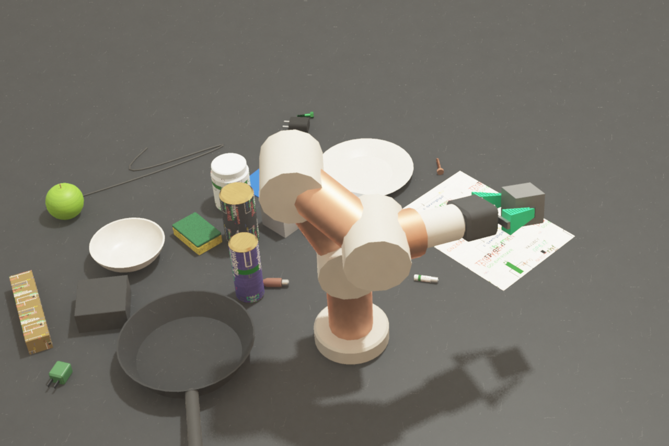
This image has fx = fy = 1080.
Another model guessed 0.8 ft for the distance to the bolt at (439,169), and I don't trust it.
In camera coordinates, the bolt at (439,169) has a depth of 7.4 ft.
